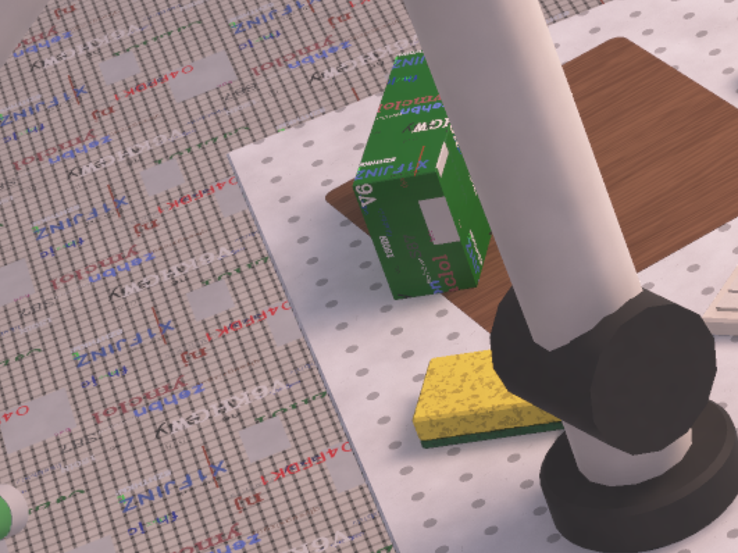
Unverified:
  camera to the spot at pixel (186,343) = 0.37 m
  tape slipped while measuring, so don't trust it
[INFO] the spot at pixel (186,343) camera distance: 4.45 m.
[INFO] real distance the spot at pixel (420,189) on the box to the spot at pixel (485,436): 0.21 m.
